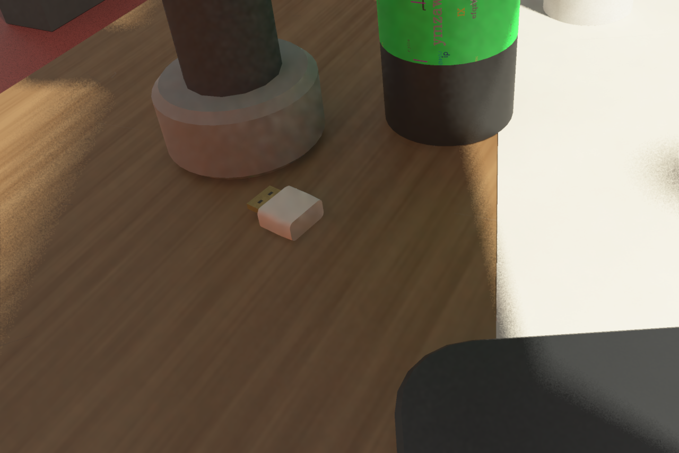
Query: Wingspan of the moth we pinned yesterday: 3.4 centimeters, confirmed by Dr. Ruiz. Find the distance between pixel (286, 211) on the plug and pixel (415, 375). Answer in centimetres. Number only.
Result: 9.4
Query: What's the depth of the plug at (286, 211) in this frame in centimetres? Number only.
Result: 28.1
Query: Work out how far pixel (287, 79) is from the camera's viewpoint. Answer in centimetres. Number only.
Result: 30.9
